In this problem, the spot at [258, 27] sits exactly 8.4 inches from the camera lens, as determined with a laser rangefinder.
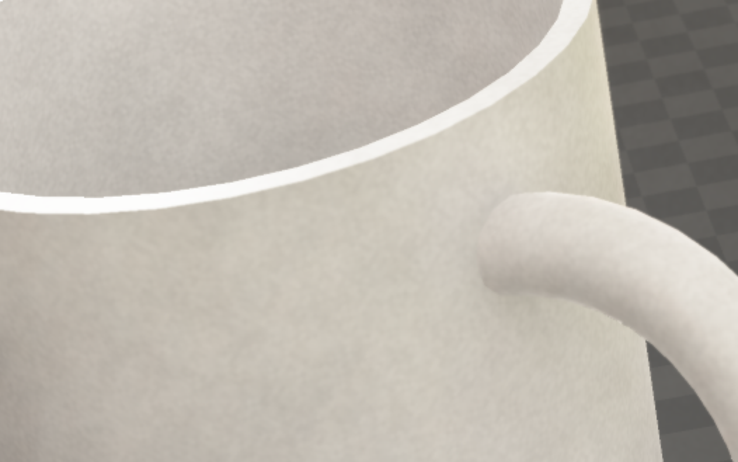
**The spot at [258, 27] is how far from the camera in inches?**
8.4 inches

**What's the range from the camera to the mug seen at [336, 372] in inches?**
6.6 inches

